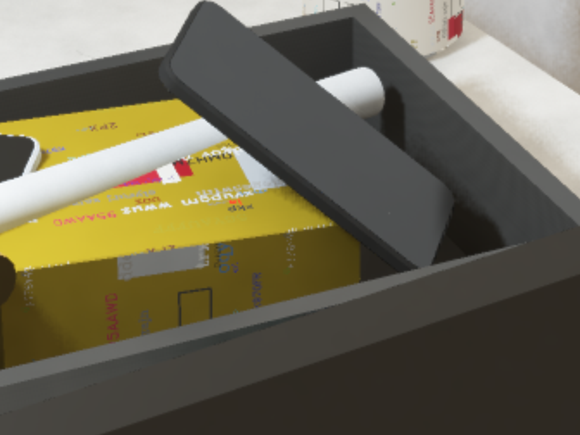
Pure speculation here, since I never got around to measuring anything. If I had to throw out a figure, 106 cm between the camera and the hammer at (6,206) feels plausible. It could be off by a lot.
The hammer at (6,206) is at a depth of 137 cm.
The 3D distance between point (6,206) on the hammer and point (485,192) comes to 23 cm.
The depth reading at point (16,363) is 137 cm.
